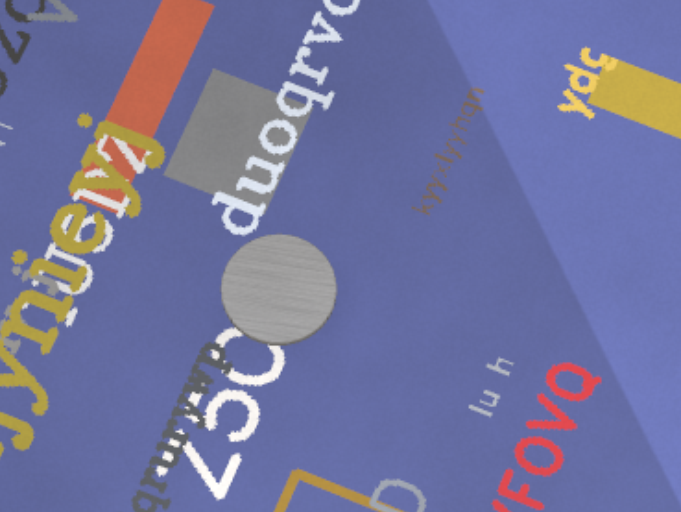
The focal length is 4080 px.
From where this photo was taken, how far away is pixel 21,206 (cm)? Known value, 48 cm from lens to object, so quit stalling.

48 cm

